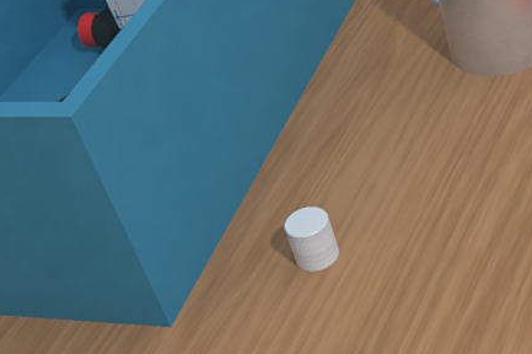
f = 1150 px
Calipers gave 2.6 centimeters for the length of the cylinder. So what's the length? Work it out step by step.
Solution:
Actual span: about 2.6 cm (from the question)
Answer: 2.6 cm
